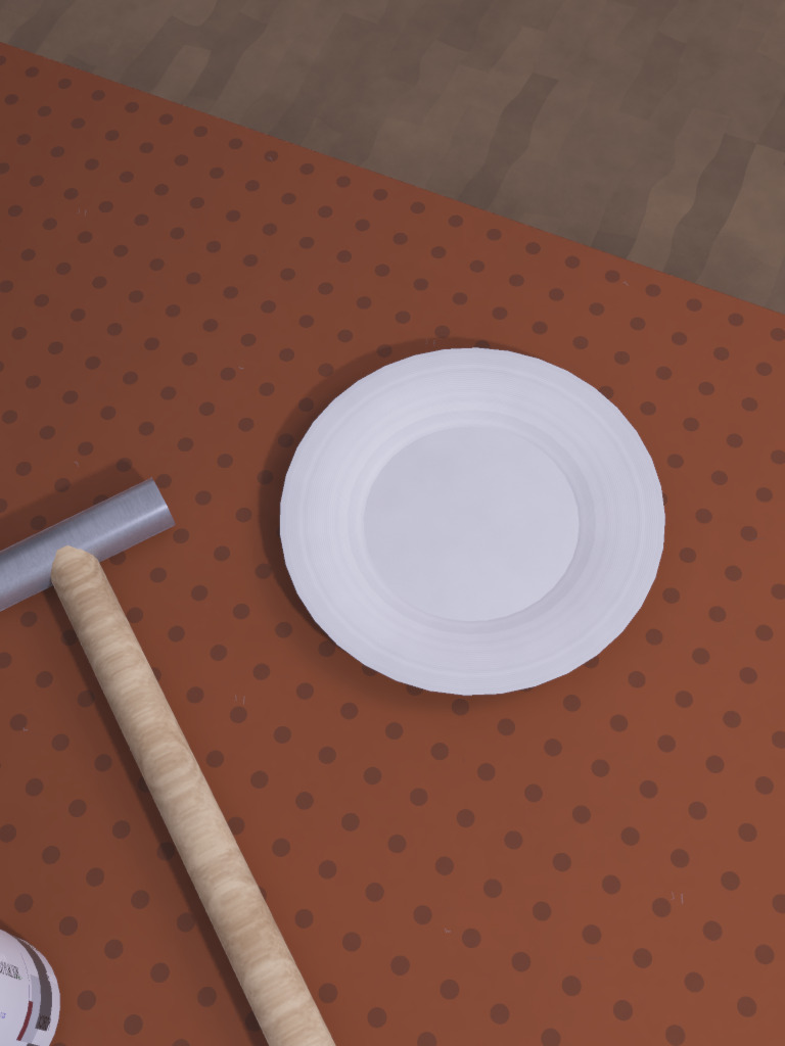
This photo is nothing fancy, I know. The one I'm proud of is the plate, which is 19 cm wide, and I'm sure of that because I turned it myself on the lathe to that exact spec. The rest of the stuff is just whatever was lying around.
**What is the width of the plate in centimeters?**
Based on your figure, 19 centimetres.

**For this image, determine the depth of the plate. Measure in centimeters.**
The depth is 66.5 centimetres.

